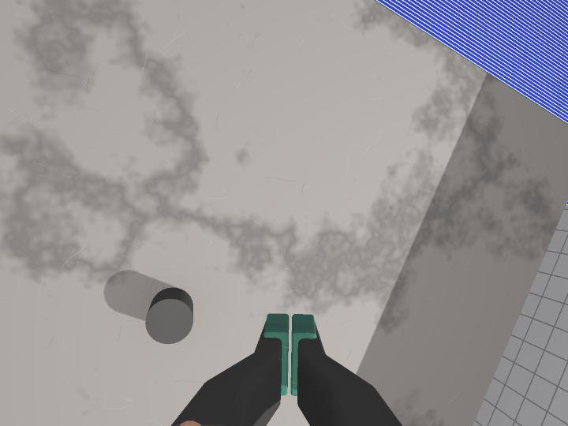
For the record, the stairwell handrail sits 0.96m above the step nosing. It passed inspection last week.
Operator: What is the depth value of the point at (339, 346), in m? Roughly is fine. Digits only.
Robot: 0.34
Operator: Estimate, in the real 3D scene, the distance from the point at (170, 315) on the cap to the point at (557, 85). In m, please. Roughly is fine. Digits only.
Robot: 1.46
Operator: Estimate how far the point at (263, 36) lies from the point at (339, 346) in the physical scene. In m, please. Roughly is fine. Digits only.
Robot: 0.27
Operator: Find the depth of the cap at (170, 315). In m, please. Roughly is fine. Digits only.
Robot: 0.27
